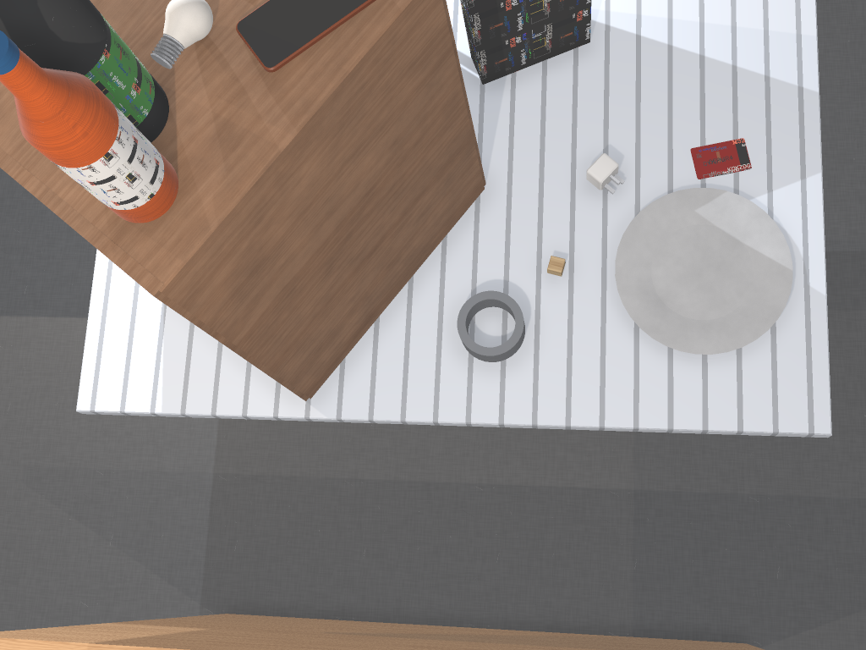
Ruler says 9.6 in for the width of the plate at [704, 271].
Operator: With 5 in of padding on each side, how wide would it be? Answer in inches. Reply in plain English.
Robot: That comes to 19.6 in.
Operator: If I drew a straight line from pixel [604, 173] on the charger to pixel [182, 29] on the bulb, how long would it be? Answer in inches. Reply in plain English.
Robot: I get 28.3 in.
